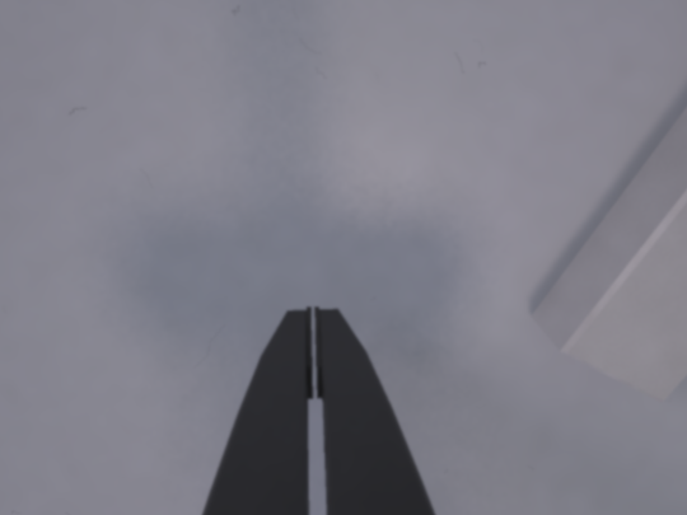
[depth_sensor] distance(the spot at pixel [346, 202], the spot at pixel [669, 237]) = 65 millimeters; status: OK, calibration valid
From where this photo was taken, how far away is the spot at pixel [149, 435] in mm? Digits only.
131

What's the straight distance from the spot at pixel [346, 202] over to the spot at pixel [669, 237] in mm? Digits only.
65

